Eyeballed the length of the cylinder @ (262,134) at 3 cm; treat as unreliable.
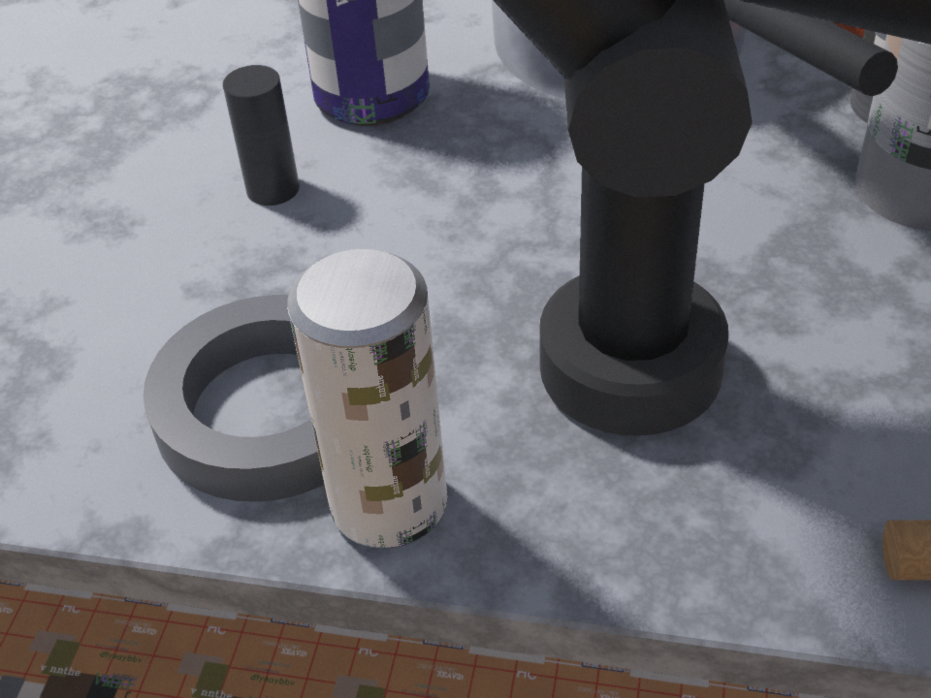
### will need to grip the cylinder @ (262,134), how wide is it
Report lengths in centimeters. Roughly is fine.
3 cm

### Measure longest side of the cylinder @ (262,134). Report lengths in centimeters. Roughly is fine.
8 cm

